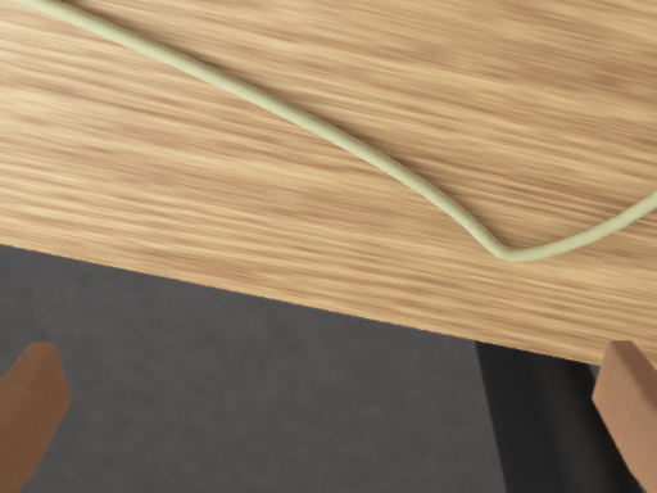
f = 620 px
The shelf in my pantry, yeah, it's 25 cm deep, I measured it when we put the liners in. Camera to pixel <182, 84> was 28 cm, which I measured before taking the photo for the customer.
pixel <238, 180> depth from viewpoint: 31 cm
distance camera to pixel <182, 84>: 28 cm
